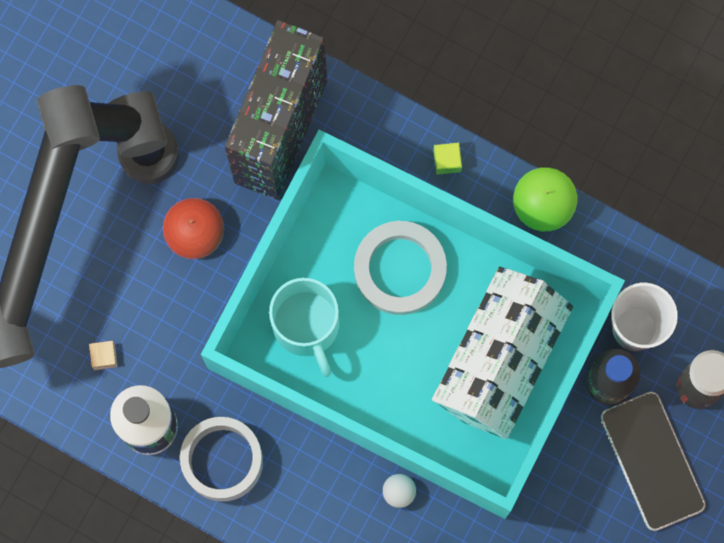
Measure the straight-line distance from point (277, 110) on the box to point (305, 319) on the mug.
Approx. 29 centimeters
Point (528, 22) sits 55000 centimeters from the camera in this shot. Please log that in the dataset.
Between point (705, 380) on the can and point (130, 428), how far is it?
Approx. 66 centimeters
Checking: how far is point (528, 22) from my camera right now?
55000 centimeters can't be right. It looks like about 375 centimeters.
